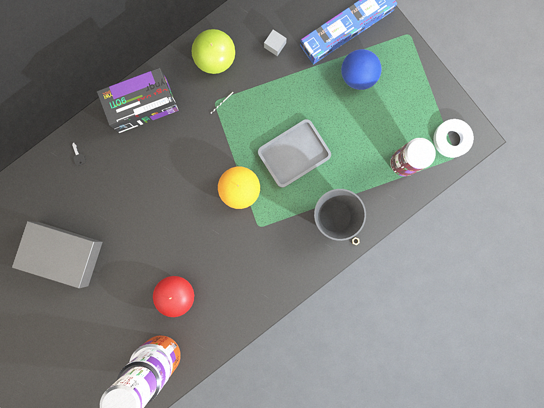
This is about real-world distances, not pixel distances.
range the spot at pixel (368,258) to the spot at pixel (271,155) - 29.7 inches.
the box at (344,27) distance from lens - 47.3 inches.
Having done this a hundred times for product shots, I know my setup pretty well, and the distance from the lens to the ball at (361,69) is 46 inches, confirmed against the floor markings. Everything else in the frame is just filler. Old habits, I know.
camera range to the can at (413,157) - 43.2 inches.
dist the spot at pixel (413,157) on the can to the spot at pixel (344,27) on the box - 11.5 inches.
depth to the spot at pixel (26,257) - 45.4 inches.
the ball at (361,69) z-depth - 46 inches.
